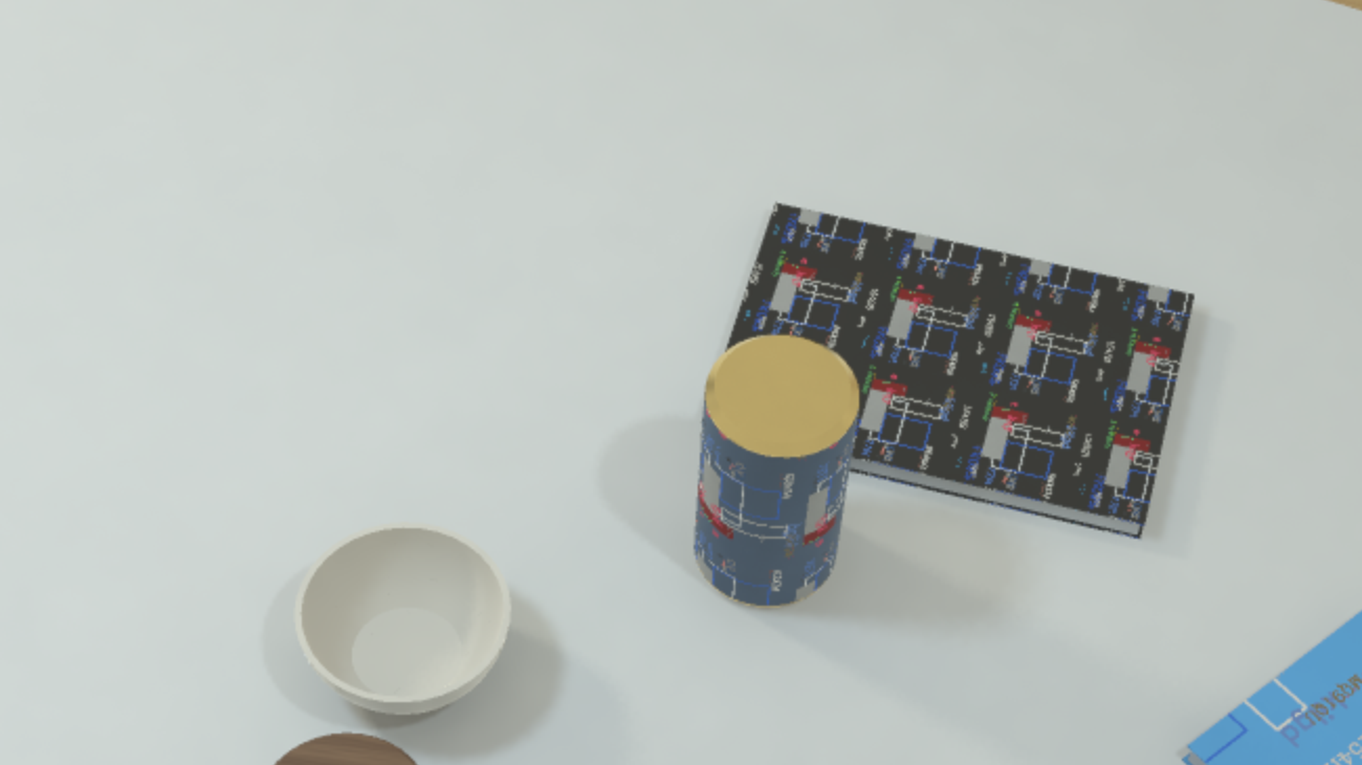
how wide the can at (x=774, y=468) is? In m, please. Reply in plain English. For the can at (x=774, y=468), the width is 0.063 m.
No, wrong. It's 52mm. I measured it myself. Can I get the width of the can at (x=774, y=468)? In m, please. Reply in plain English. For the can at (x=774, y=468), the width is 0.052 m.
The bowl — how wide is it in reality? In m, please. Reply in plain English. For the bowl, the width is 0.077 m.
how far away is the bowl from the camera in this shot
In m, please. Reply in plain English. In camera coordinates, the bowl has a depth of 0.973 m.
